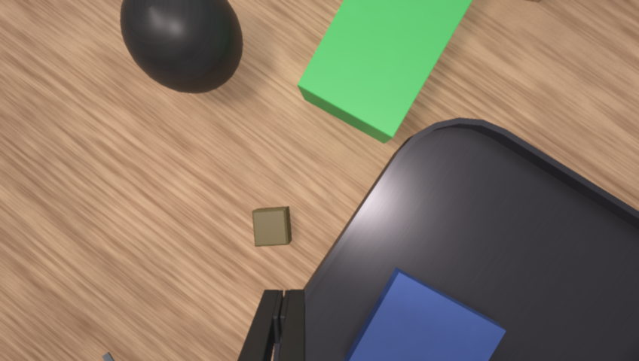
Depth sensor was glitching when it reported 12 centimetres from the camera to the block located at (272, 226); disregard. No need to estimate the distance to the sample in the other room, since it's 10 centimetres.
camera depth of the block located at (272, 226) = 16 centimetres
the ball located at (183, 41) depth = 12 centimetres
